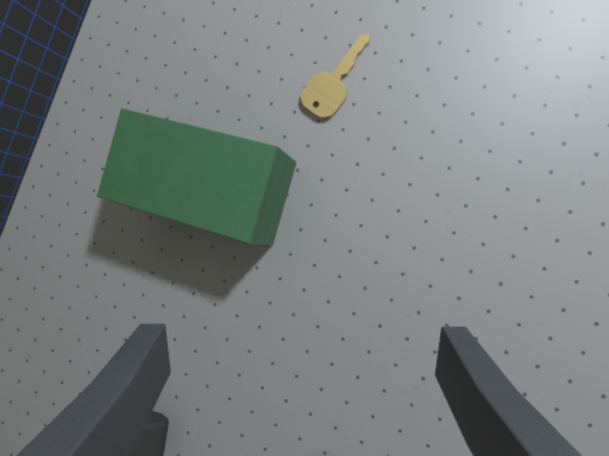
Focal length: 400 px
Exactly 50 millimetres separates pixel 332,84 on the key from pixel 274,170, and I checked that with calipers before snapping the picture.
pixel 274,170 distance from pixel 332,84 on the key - 50 millimetres
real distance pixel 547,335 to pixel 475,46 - 116 millimetres
